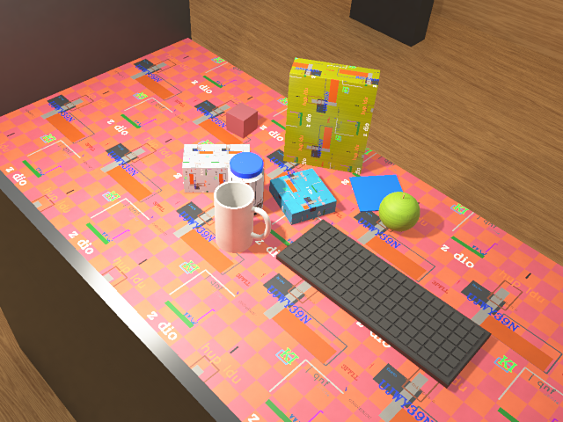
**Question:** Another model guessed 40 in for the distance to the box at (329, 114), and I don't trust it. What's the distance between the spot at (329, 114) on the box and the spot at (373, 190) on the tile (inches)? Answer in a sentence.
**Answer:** That's roughly 7.1 in.

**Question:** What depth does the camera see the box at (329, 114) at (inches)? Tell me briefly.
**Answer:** Roughly 45.7 in.

